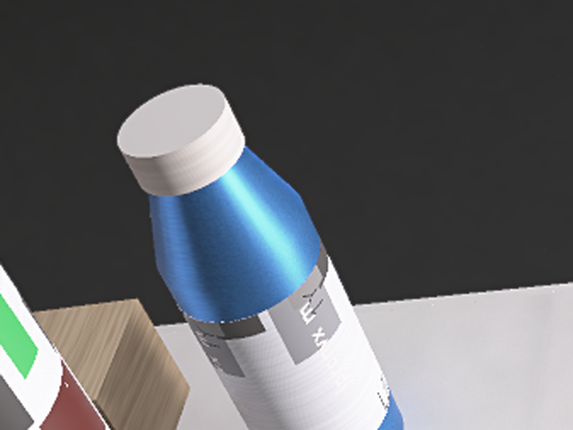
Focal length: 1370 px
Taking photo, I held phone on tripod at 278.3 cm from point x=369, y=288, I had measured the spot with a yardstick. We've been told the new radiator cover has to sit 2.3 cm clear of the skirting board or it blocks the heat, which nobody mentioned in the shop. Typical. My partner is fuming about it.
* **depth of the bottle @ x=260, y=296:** 45.7 cm
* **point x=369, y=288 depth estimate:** 278.3 cm
